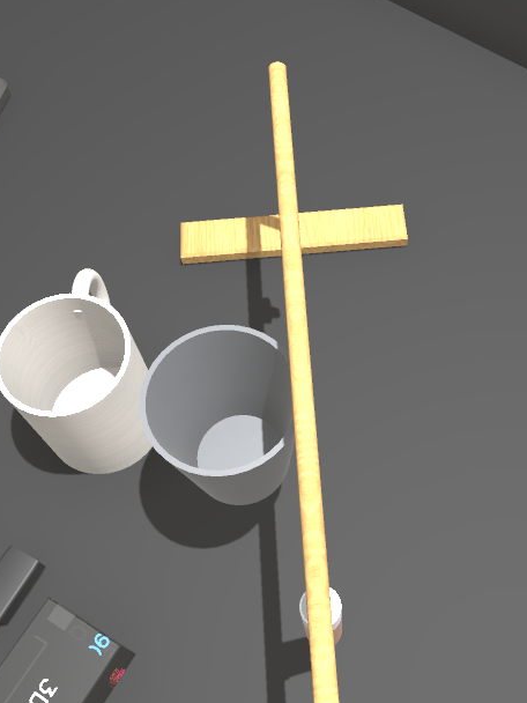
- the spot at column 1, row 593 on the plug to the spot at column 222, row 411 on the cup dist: 6.5 inches
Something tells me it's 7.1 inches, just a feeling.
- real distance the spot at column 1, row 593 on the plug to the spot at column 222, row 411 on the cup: 6.5 inches
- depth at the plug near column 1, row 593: 20 inches
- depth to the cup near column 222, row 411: 19.9 inches
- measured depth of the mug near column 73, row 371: 22.5 inches
